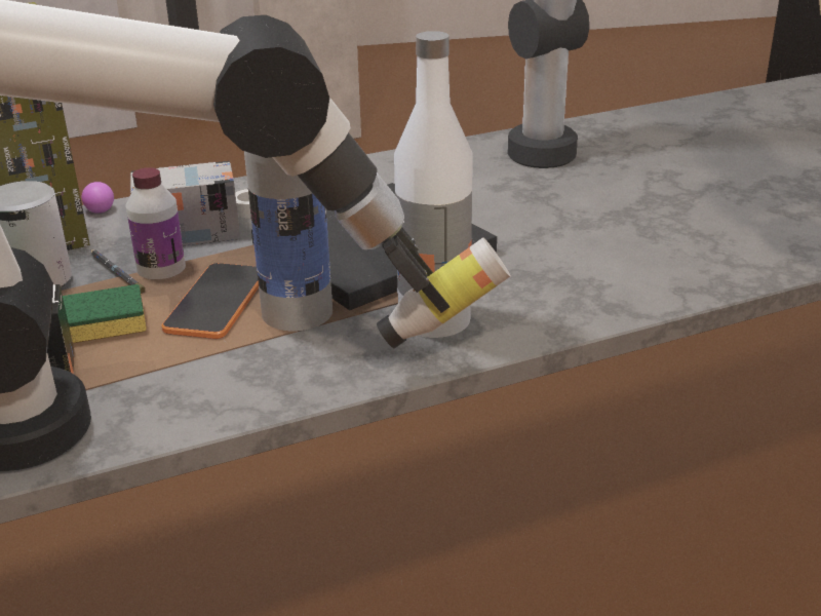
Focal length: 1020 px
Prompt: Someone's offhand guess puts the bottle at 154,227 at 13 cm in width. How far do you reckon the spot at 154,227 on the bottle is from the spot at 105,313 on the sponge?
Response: It's about 12.9 cm.

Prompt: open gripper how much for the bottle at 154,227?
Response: roughly 5.3 cm

